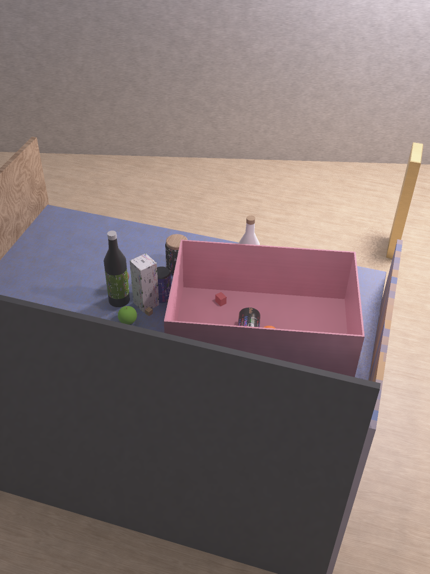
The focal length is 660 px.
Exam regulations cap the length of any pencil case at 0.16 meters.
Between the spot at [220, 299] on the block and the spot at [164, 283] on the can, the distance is 0.21 meters.
